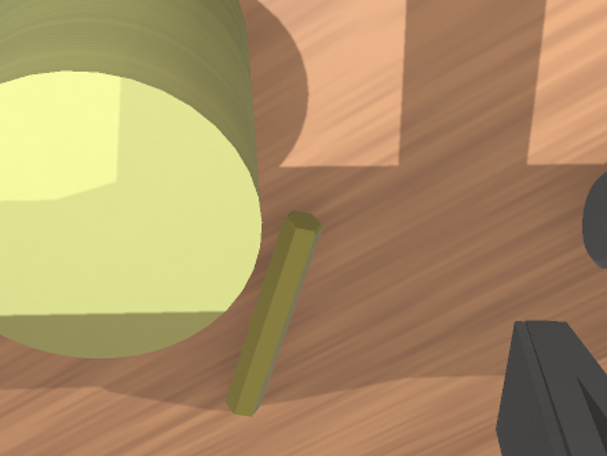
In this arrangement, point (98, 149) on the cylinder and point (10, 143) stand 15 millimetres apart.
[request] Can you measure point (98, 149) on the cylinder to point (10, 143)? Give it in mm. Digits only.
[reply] 15
